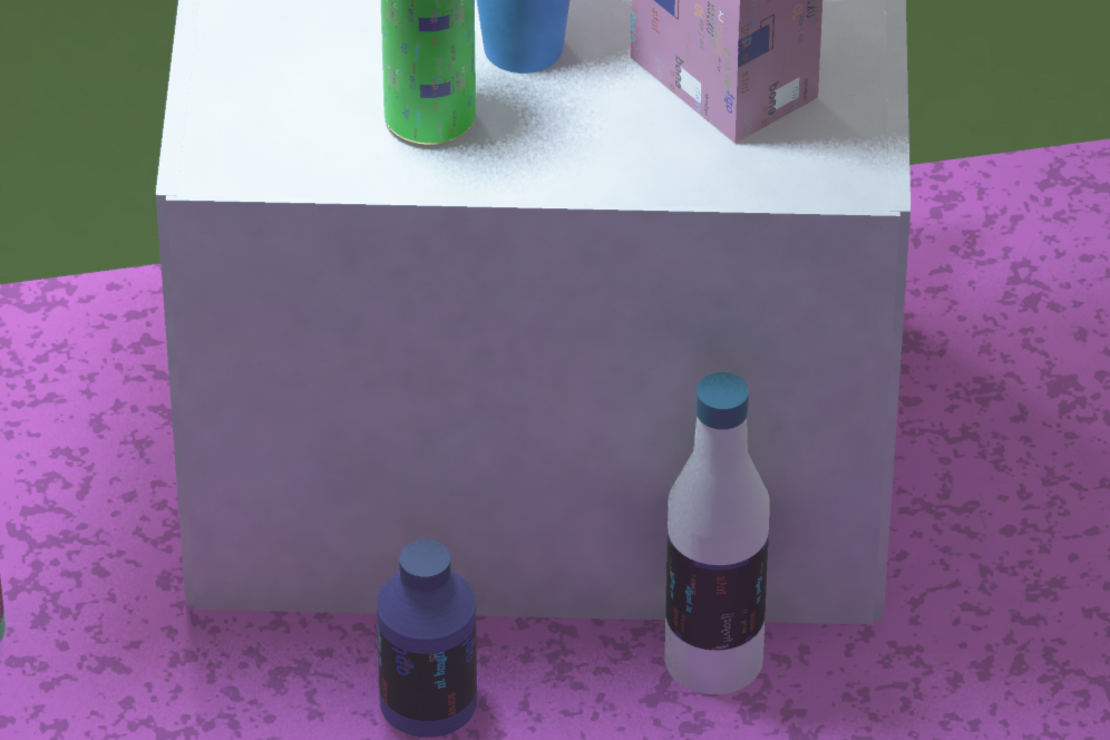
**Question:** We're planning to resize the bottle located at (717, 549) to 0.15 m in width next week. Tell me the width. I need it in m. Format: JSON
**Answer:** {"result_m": 0.06}

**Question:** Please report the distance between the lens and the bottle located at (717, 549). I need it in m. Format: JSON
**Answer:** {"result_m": 3.16}

